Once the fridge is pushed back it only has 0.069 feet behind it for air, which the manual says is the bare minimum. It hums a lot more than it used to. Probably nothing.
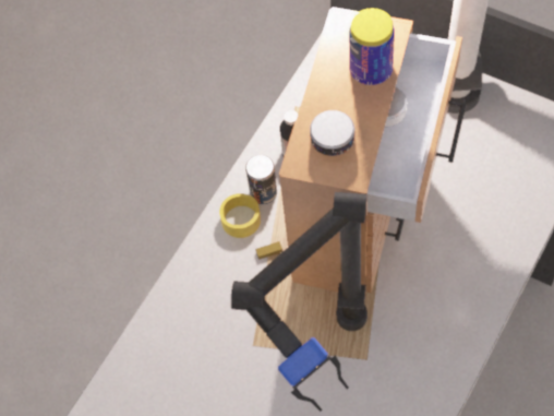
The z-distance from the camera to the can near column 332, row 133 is 6.8 feet.
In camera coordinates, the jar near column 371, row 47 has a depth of 6.7 feet.
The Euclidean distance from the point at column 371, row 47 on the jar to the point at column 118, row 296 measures 5.6 feet.
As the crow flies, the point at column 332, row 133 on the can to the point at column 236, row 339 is 1.9 feet.
